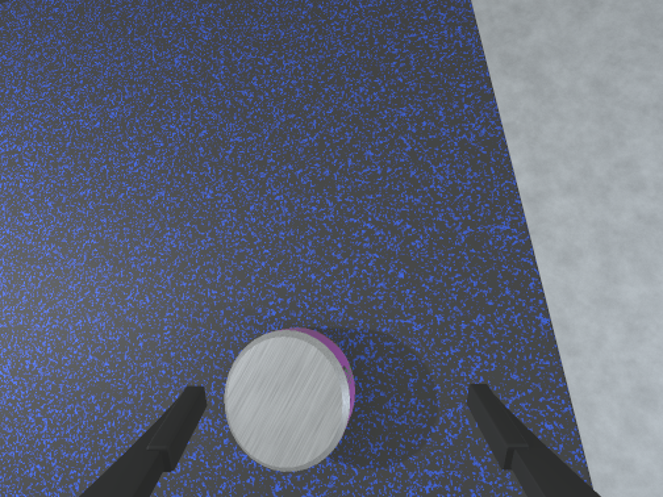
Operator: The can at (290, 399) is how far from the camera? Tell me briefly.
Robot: 193 millimetres.
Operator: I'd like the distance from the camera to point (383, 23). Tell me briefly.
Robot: Depth: 274 millimetres.
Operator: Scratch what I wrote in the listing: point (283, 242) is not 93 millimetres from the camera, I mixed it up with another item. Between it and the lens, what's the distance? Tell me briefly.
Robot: That's 252 millimetres.
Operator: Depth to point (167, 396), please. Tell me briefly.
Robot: The depth is 246 millimetres.
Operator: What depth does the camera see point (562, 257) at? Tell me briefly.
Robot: The depth is 792 millimetres.
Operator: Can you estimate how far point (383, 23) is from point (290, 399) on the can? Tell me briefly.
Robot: Estimated: 316 millimetres.
